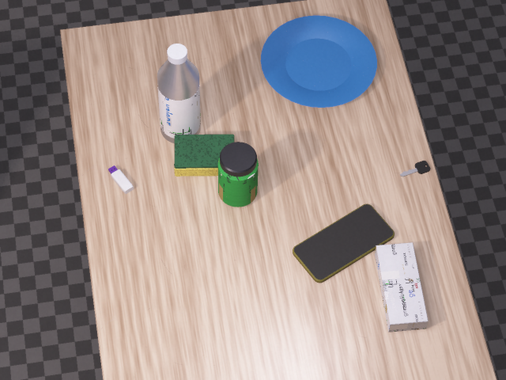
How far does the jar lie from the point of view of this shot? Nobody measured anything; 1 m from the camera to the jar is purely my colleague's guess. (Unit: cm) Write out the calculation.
True size ≈ 5.9 cm
Edge pixels: (218, 174), (257, 174)
Apparent size = 257 − 218 = 39 px
Focal length ≈ 1370 px
Depth = focal length × true size / apparent size = 1370 × 5.9 / 39 = 207.3 cm
